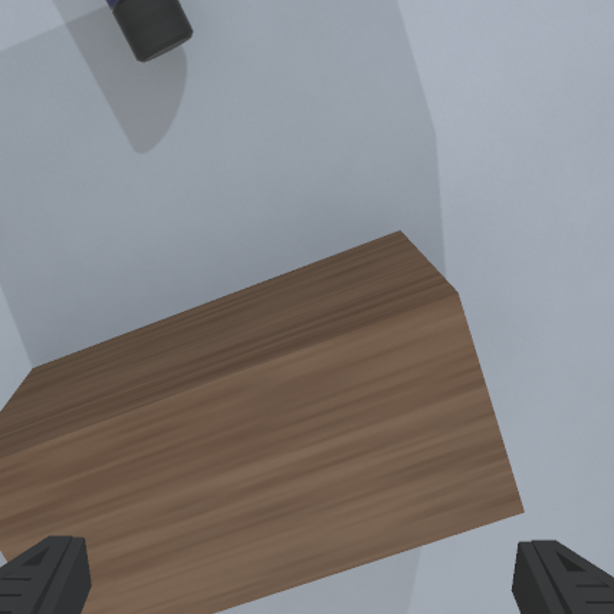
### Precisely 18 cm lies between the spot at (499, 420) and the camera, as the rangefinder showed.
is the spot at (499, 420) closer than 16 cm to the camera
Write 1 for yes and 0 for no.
0

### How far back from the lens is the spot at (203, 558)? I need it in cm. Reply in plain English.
It's 13 cm away.

